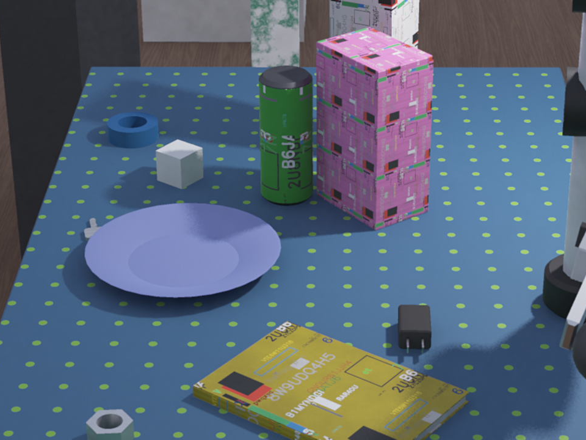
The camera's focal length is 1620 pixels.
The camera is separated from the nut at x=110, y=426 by 129 centimetres.
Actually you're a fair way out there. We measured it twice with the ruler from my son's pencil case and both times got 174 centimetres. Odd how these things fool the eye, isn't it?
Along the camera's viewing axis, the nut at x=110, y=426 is 174 centimetres out.
